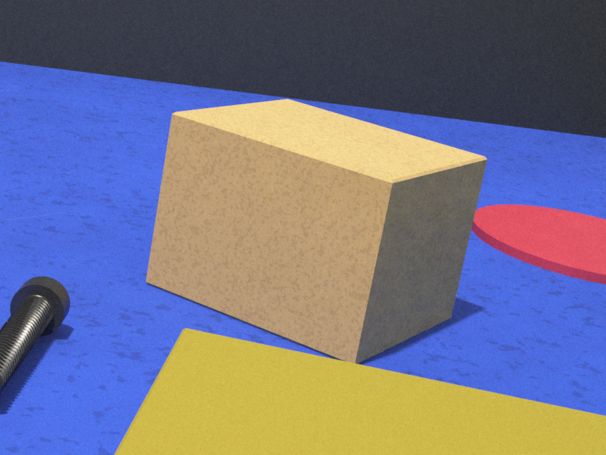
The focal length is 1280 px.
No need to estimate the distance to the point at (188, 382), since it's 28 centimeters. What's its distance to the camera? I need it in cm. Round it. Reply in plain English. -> Using the given value, 28 centimeters.
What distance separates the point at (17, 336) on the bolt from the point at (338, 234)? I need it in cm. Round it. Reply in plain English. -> It comes to 10 centimeters.
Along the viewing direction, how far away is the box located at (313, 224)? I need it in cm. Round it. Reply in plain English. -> The depth is 39 centimeters.
